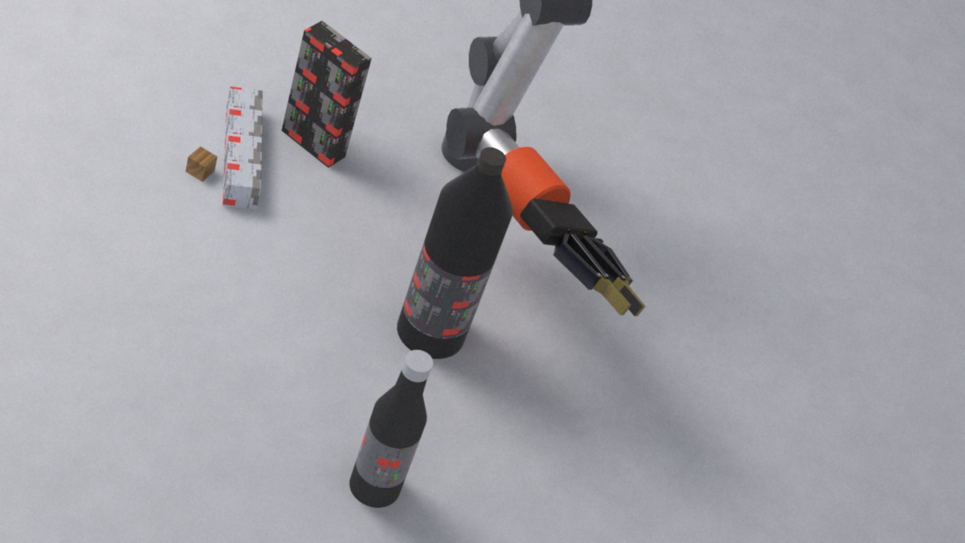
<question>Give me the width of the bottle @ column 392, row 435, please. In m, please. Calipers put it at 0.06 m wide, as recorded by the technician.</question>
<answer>0.06 m</answer>
